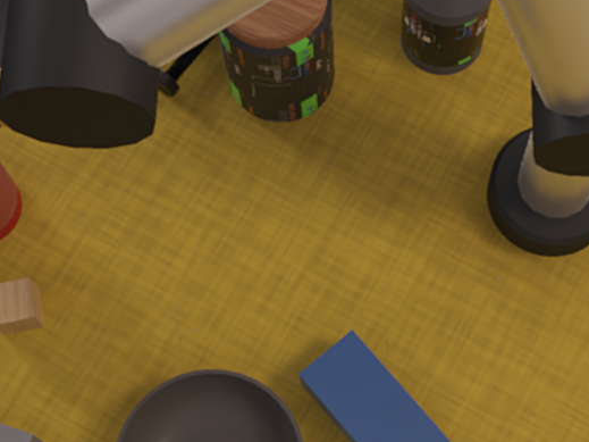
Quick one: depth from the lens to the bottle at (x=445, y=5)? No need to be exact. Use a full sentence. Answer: The bottle at (x=445, y=5) has a depth from the camera of 92 cm.
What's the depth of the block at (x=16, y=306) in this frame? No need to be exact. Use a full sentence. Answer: In camera coordinates, the block at (x=16, y=306) has a depth of 94 cm.
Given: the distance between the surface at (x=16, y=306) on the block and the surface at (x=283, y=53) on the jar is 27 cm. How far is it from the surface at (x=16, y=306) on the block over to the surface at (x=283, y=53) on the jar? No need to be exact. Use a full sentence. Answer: The straight-line distance between the surface at (x=16, y=306) on the block and the surface at (x=283, y=53) on the jar is 27 cm.
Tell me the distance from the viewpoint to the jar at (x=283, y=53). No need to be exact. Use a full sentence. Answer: The jar at (x=283, y=53) is at a depth of 92 cm.
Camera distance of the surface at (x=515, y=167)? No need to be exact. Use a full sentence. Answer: The surface at (x=515, y=167) has a depth from the camera of 98 cm.
